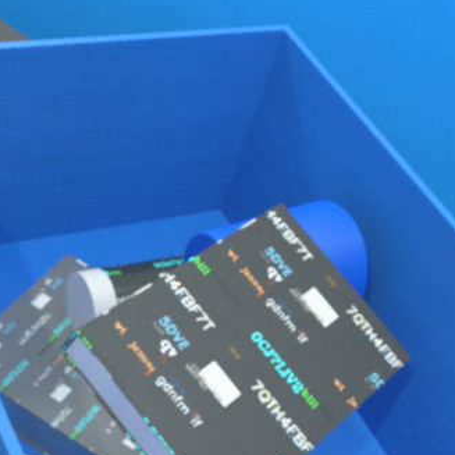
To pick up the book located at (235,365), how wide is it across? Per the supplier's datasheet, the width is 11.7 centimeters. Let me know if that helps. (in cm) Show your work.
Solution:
Physical size ≈ 11.7 cm, as given
No estimate is needed, so the answer is 11.7 cm.
